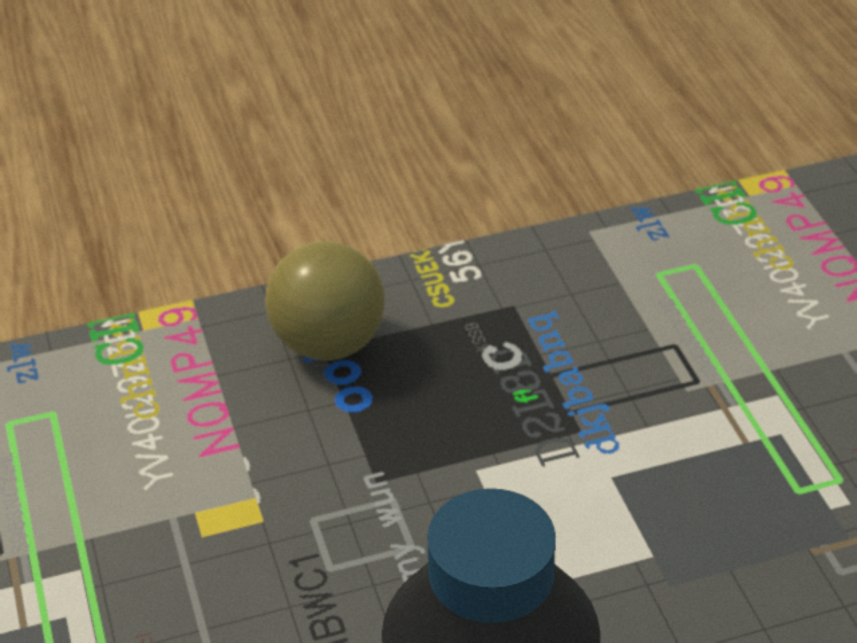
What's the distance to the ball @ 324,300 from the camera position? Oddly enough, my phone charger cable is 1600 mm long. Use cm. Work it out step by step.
Actual size ~ 4.2 cm
Edges: (265, 300), (383, 300)
Size in pixels = 383 - 265 = 118 px
Focal length ~ 1680 px
Depth = focal length * actual size / size in pixels = 1680 * 4.2 / 118 = 59.8 cm
